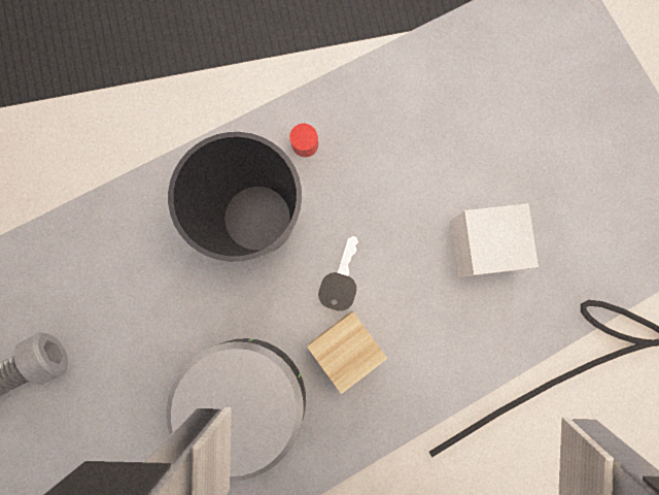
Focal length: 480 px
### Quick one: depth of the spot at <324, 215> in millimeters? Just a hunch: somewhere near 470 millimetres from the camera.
352 millimetres.

